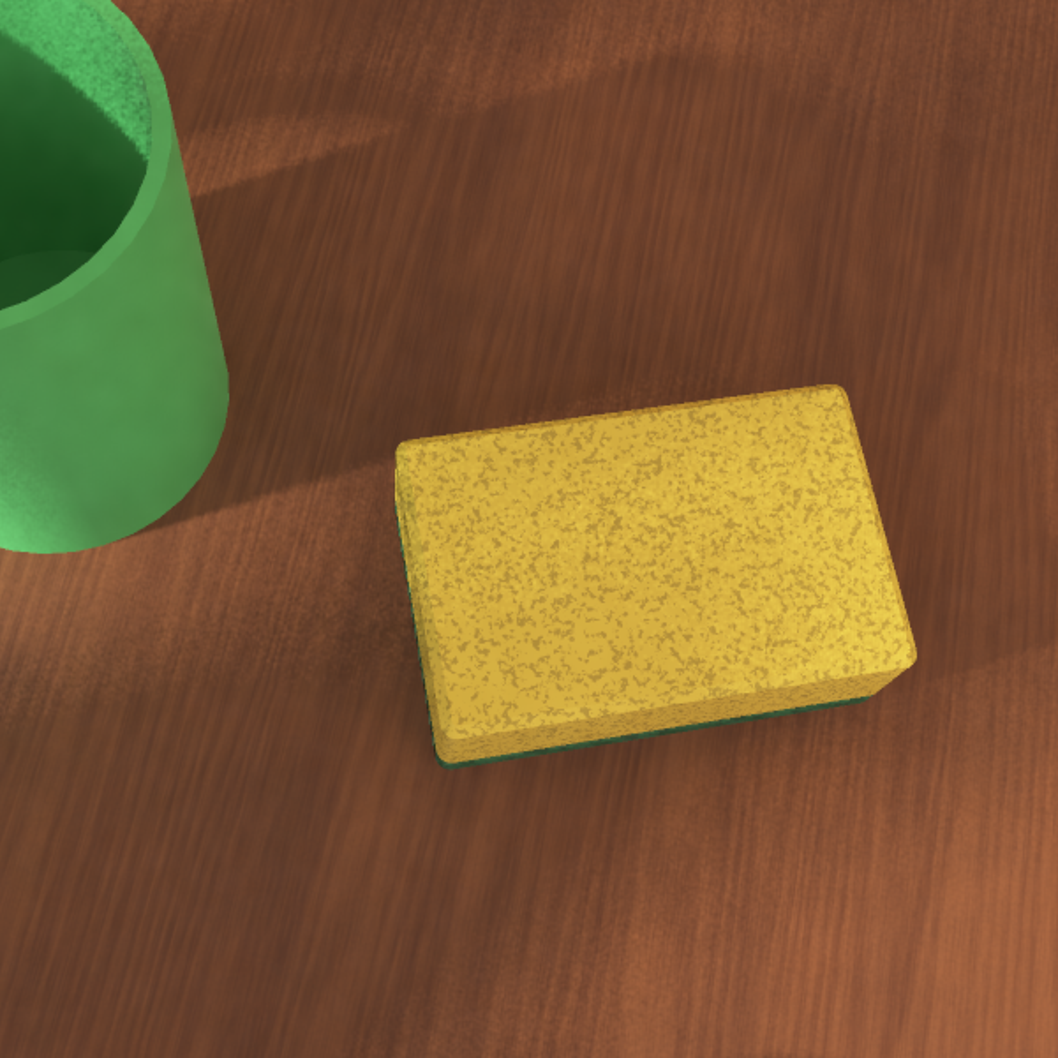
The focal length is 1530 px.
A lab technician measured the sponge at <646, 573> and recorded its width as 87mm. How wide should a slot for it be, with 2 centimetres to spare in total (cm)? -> That would be 10.7 centimetres.
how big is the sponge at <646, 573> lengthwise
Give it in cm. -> It's 12.6 centimetres long.
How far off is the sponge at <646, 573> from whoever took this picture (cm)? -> That's 39.8 centimetres.
